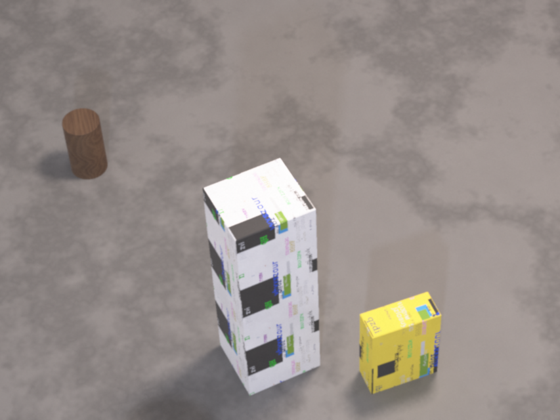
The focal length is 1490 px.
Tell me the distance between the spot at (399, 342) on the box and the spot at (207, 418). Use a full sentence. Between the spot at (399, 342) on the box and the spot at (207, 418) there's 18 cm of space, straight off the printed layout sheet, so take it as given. As the crow flies, the spot at (399, 342) on the box to the spot at (207, 418) is 18 cm.
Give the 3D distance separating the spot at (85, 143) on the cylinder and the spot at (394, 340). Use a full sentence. From the spot at (85, 143) on the cylinder to the spot at (394, 340) it is 38 cm.
